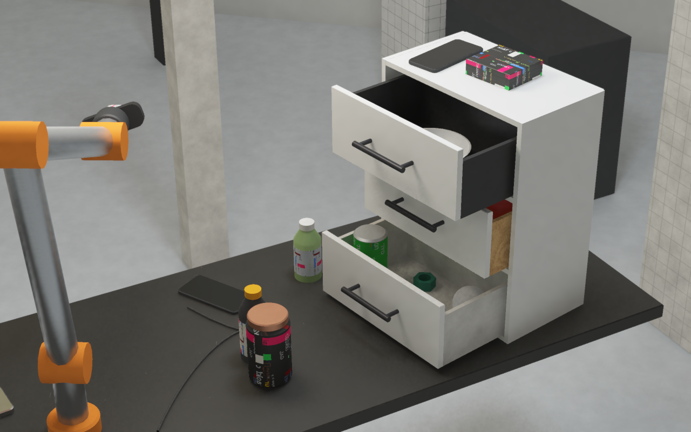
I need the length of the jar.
0.15 meters
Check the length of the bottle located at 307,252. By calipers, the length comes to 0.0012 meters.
0.0012 meters can't be right. It looks like about 0.13 meters.
